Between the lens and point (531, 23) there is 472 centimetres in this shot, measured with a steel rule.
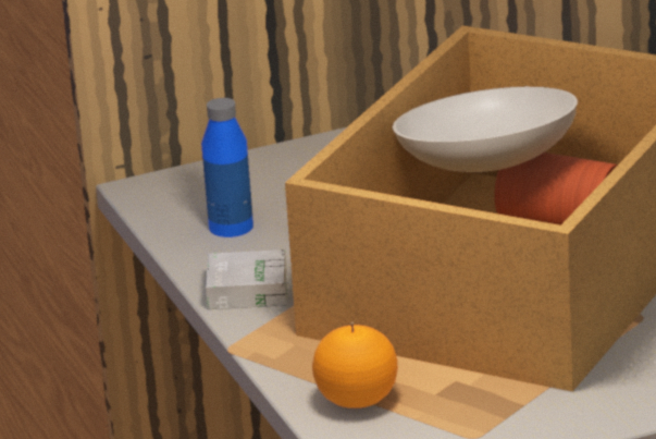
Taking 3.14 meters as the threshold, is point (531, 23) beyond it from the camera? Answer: Yes
